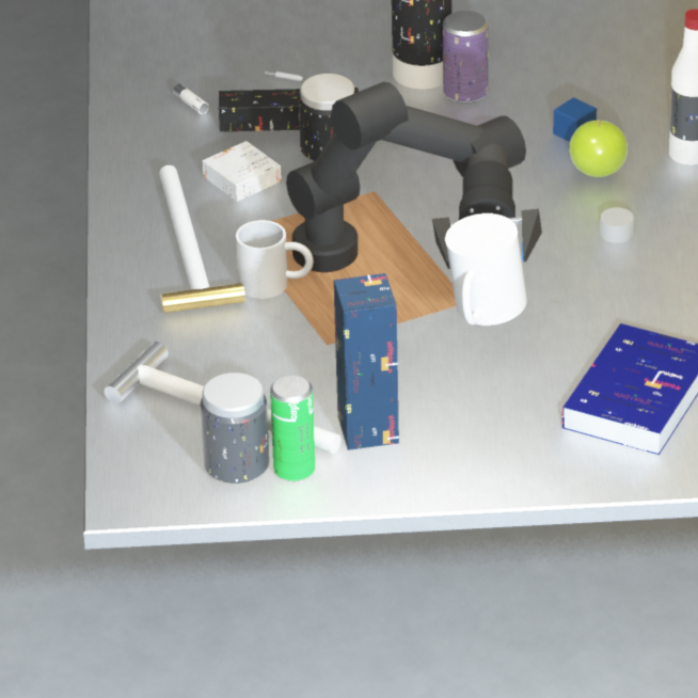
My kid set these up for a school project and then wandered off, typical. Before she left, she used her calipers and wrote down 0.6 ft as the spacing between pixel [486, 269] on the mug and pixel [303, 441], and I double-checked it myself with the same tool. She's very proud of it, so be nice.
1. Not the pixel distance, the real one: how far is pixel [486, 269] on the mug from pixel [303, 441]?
It comes to 0.6 ft.
